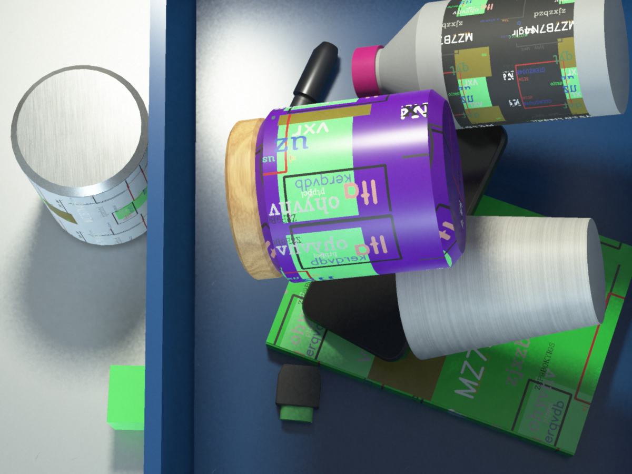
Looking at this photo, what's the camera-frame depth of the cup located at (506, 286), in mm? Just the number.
718

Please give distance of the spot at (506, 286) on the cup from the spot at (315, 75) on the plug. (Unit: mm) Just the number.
219

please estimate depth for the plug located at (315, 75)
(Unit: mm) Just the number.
874

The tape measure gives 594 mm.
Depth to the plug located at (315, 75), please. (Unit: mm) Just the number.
594

